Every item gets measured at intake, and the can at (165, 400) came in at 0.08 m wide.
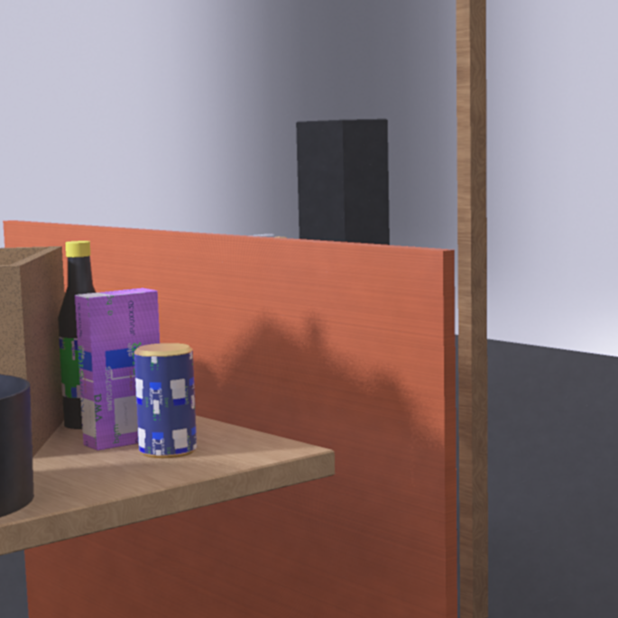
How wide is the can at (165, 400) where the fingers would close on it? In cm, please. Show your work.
Real size = 8.0 cm, as given
So the width is 8.0 cm.
